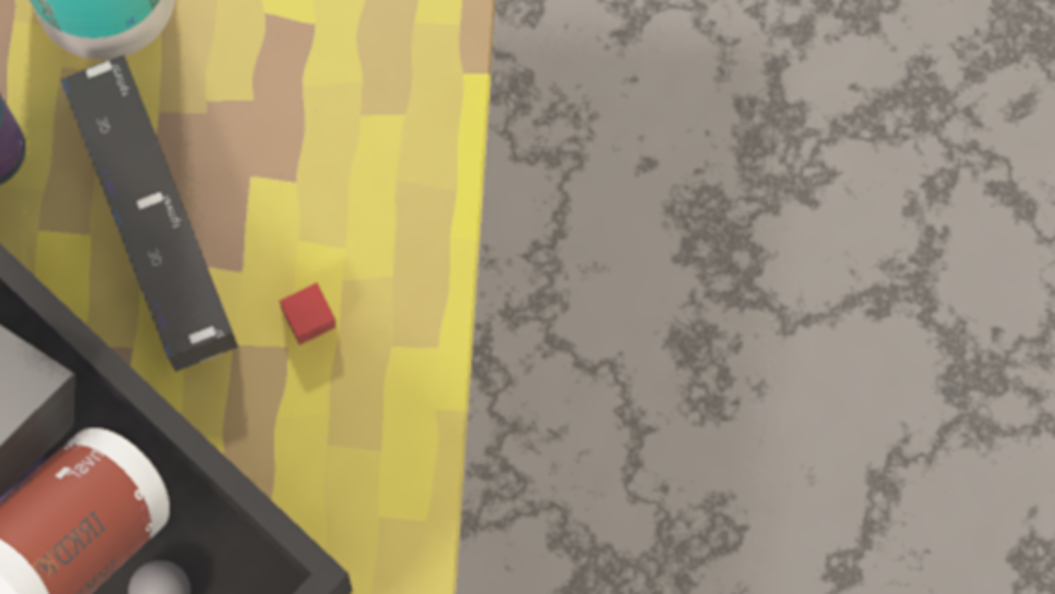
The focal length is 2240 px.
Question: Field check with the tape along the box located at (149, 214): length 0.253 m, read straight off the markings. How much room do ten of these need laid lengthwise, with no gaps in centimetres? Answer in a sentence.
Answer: That comes to 253 cm.

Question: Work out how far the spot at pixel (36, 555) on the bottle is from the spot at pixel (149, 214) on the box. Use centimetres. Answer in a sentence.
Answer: The straight-line distance between the spot at pixel (36, 555) on the bottle and the spot at pixel (149, 214) on the box is 33.7 cm.

